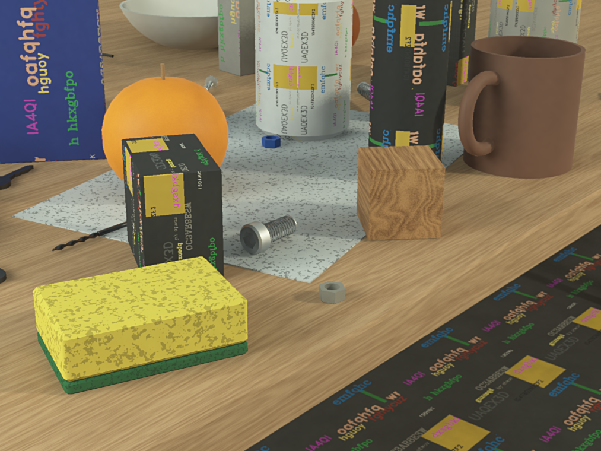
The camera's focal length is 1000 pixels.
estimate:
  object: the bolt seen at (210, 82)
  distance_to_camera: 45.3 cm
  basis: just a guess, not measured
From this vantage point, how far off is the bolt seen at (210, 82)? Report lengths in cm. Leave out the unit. 94.1
